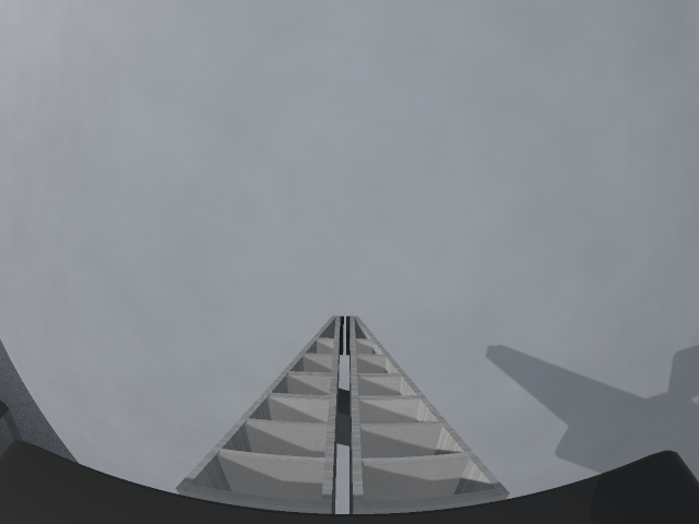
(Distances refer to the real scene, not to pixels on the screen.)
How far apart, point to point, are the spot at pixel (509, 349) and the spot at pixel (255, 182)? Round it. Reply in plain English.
A string stretched from the spot at pixel (509, 349) to the spot at pixel (255, 182) would measure 19 cm.
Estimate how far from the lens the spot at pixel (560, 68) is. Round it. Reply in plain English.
The camera sees the spot at pixel (560, 68) at a depth of 14 cm.
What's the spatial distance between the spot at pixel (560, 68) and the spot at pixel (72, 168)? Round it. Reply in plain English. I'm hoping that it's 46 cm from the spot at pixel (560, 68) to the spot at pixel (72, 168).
Measured in 3D, the distance from the spot at pixel (560, 68) to the spot at pixel (72, 168) is 31 cm.
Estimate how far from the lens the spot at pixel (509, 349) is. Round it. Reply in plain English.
The z-distance from the camera to the spot at pixel (509, 349) is 21 cm.
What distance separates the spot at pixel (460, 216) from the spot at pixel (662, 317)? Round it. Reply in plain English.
Going straight from the spot at pixel (460, 216) to the spot at pixel (662, 317) covers 20 cm.
